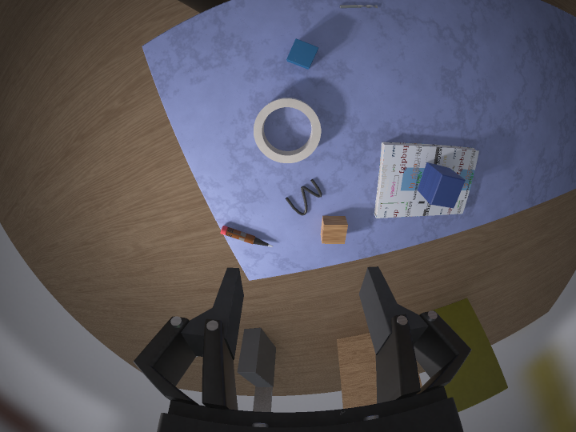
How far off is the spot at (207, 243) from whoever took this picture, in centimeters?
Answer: 157.6 cm
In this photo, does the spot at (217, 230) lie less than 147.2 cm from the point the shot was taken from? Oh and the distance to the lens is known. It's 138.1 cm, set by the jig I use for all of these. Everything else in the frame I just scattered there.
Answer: yes
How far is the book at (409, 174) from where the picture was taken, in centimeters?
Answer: 34.3 cm
